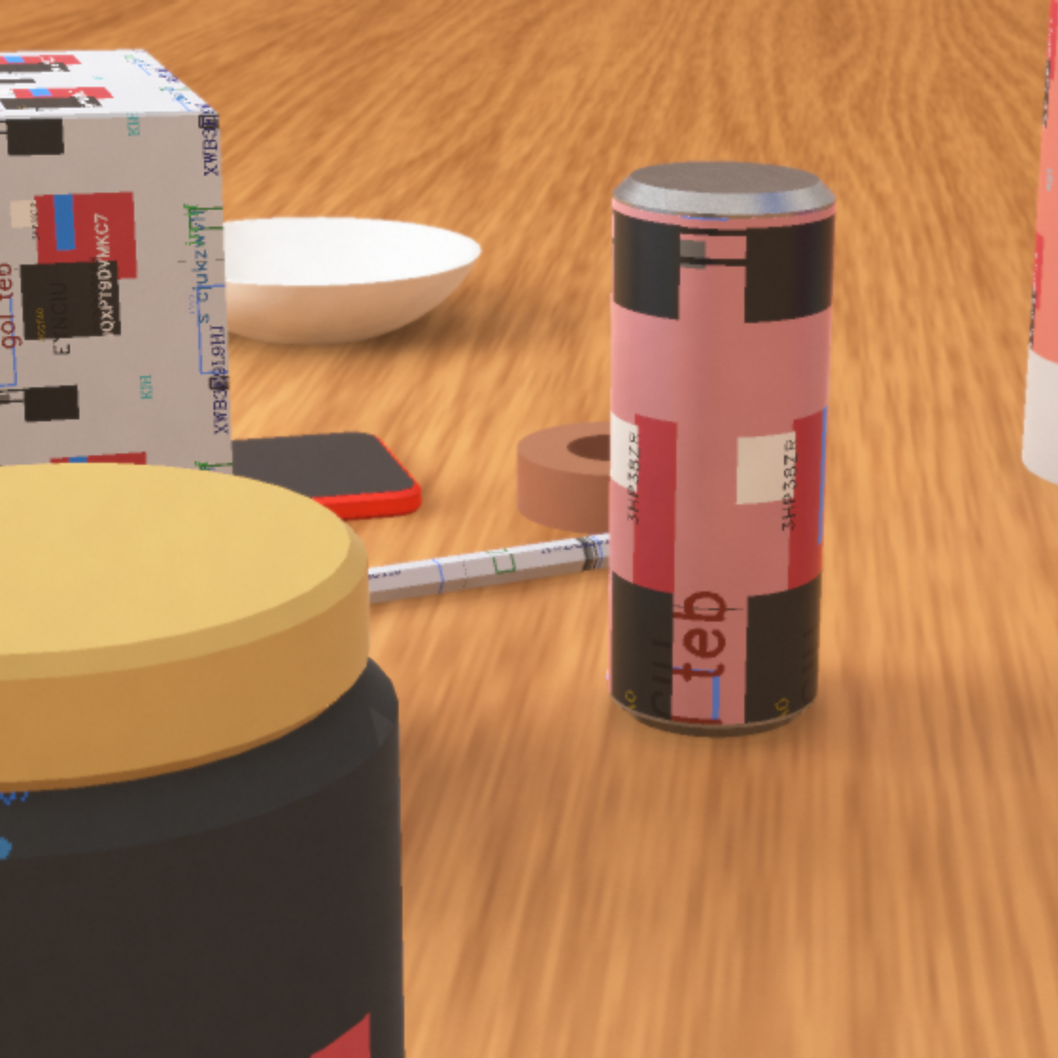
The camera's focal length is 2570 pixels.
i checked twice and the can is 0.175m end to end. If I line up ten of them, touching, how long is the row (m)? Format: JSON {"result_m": 1.75}
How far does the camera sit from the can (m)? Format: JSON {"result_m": 0.759}
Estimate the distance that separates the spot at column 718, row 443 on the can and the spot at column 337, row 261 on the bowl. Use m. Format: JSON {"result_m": 0.652}
